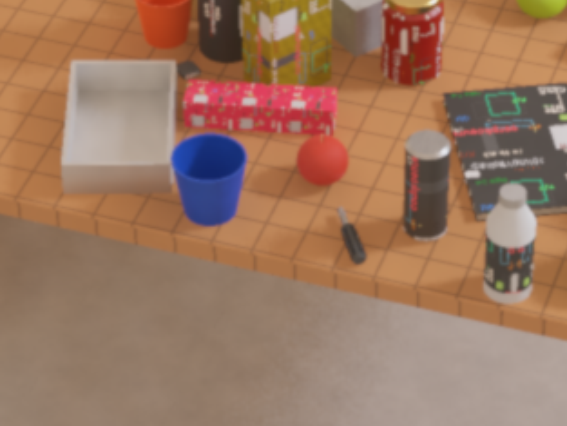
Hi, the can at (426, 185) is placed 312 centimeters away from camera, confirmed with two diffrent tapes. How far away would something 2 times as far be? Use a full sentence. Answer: Going by the figure you gave, it's 624 centimeters.
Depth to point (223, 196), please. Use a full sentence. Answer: The distance between the lens and point (223, 196) is 317 centimeters.
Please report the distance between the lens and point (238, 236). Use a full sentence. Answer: Point (238, 236) has a depth from the camera of 319 centimeters.
